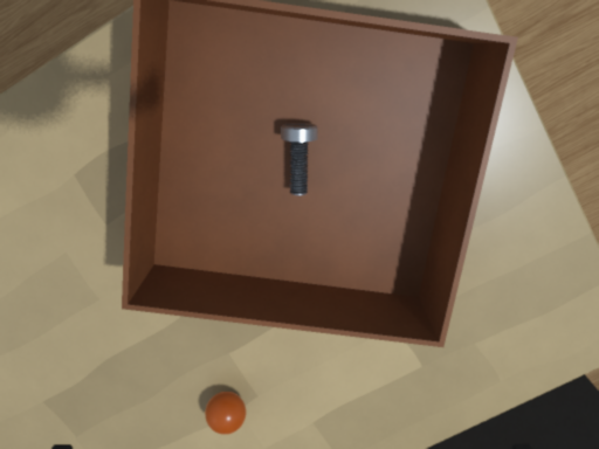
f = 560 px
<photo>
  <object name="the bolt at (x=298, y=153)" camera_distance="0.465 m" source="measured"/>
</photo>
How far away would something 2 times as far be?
0.93 m

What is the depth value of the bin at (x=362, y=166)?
0.489 m

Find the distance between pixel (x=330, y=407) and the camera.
0.568 m

